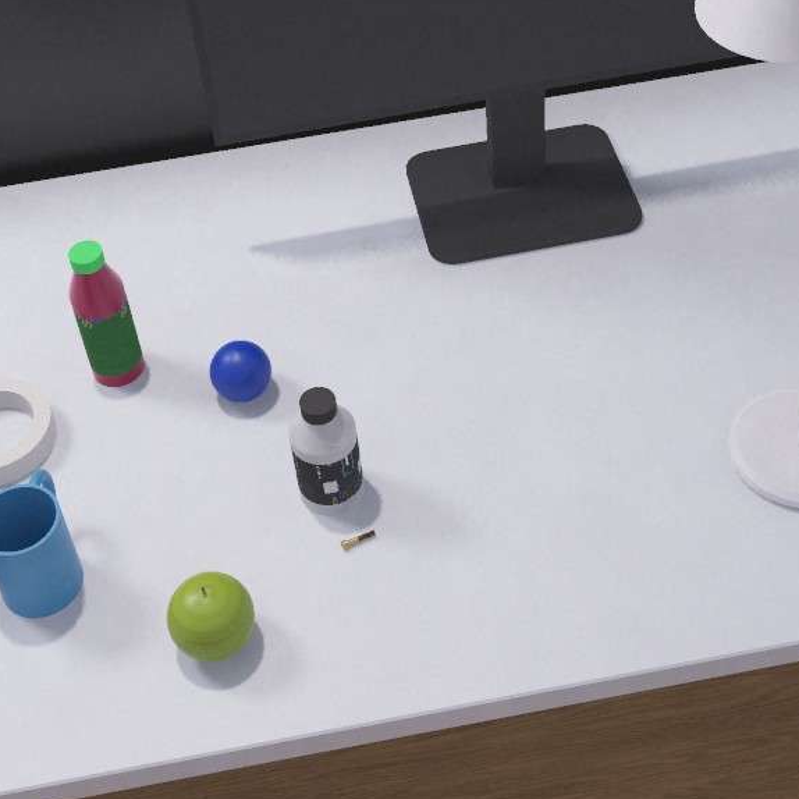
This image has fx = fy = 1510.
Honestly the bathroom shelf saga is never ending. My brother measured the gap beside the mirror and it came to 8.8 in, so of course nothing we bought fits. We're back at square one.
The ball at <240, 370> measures 2.2 in across.
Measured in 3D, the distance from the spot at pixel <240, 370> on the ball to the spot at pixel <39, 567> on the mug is 10 in.
